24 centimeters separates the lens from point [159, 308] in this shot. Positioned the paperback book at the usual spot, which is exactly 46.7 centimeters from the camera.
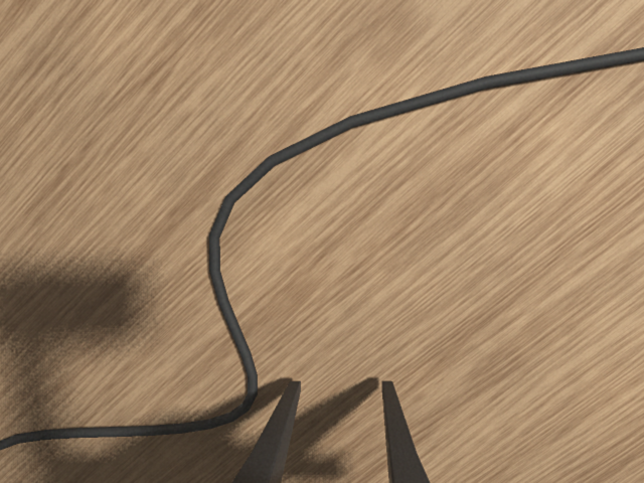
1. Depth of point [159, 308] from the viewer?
24 centimeters.
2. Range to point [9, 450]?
27.3 centimeters.
